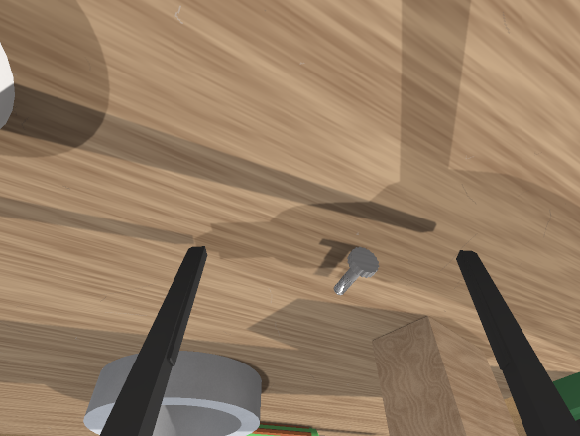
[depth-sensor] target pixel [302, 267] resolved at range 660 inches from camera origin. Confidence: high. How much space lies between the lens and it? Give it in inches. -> I think there's been a mix-up: it looks like 5.6 inches, not 660 inches.
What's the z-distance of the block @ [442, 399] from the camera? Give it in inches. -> about 5.9 inches
